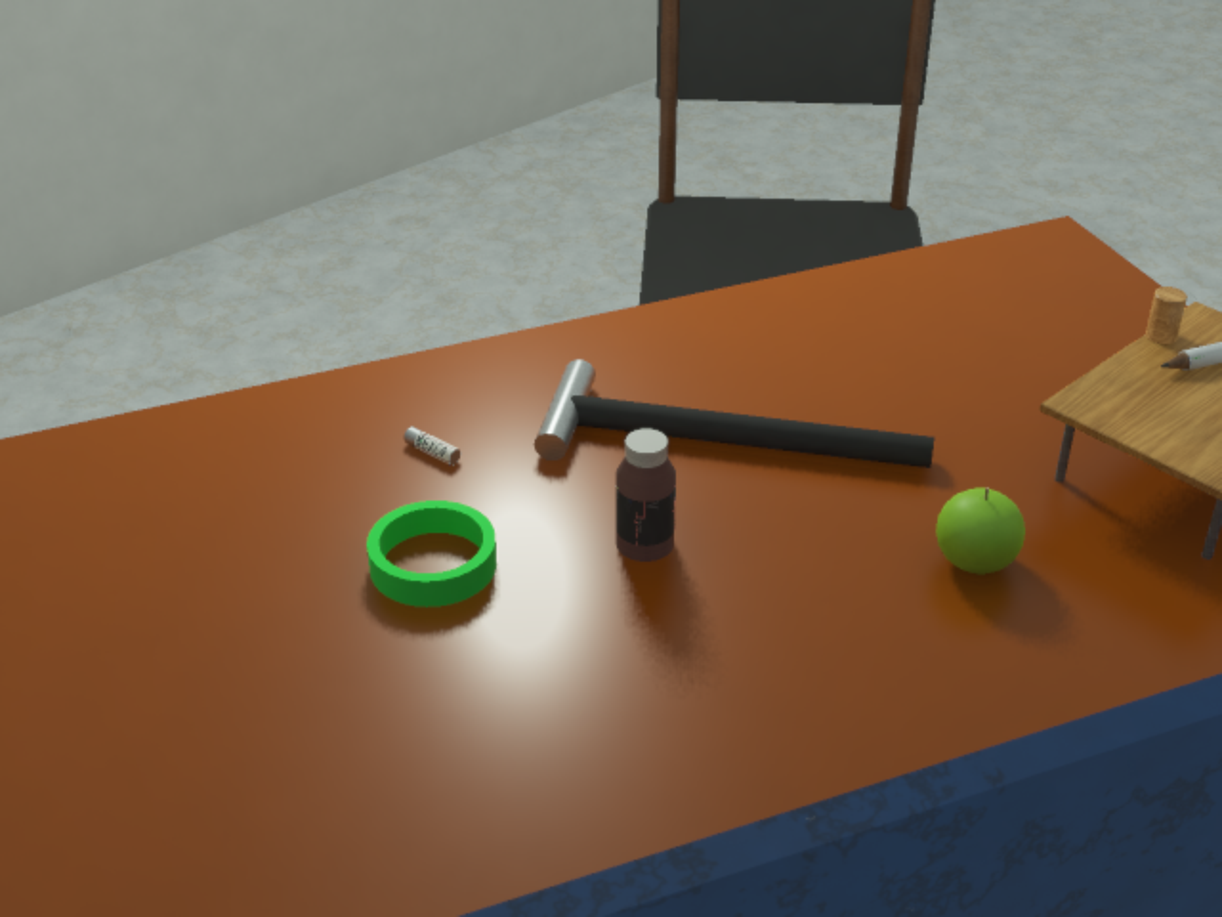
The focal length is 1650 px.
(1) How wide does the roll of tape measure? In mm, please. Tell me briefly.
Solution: Somewhere near 91 millimeters.
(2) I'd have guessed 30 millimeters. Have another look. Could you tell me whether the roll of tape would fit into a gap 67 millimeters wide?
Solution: No
